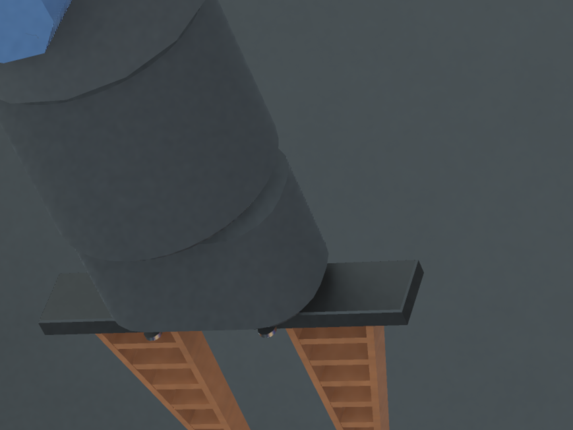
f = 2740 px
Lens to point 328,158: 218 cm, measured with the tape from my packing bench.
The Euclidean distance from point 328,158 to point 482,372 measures 21.5 cm.
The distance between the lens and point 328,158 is 218 cm.
